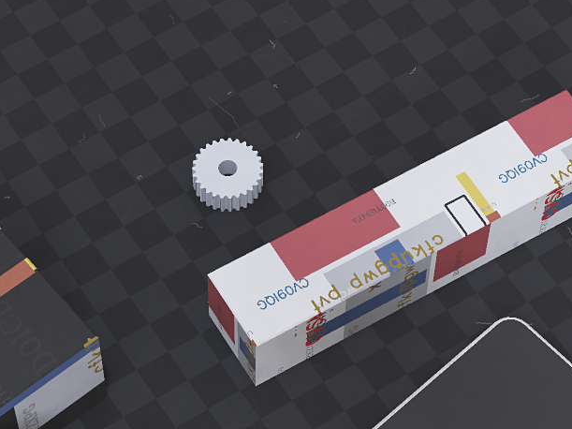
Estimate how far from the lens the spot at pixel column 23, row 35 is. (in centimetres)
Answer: 111.3 cm
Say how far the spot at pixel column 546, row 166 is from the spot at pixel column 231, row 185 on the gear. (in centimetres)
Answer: 15.3 cm
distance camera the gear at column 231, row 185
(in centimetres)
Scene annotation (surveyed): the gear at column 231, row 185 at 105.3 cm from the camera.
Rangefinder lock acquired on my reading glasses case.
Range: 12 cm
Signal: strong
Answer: 105.3 cm
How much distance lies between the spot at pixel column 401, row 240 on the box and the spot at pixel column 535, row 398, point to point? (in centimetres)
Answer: 9.6 cm
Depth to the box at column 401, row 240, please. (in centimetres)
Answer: 100.5 cm
